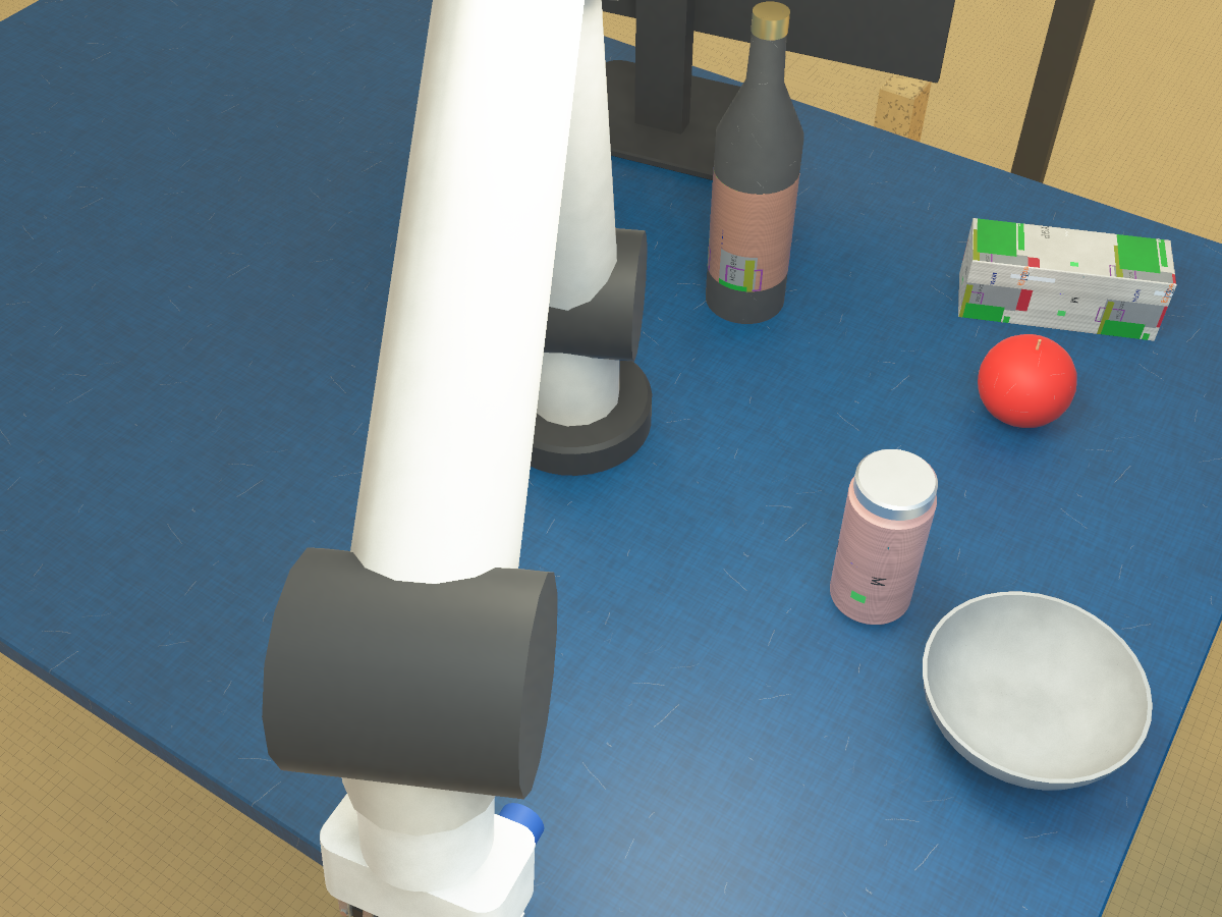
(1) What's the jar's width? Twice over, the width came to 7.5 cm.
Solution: 7.5 cm
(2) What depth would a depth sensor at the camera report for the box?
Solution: The depth is 148.8 cm.
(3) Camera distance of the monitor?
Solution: That's 163.6 cm.
